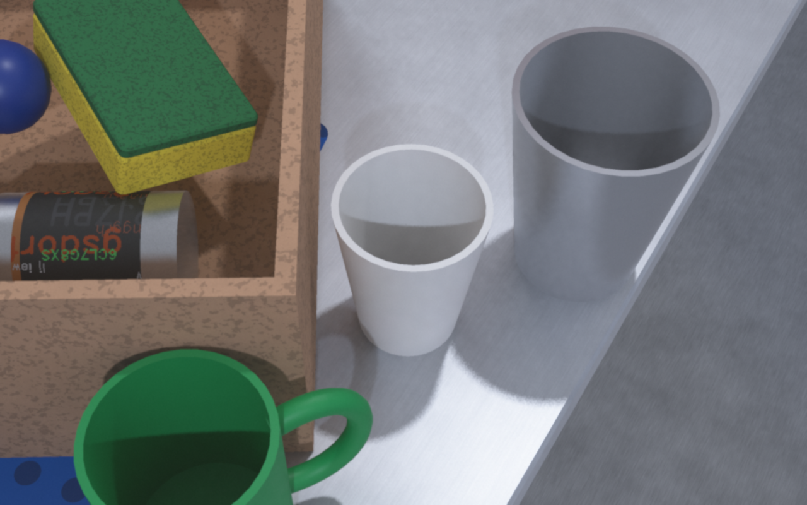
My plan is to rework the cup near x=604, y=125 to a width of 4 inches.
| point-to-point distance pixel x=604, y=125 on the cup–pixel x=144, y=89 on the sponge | 8 inches |
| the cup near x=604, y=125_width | 3 inches |
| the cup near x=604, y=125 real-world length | 5 inches |
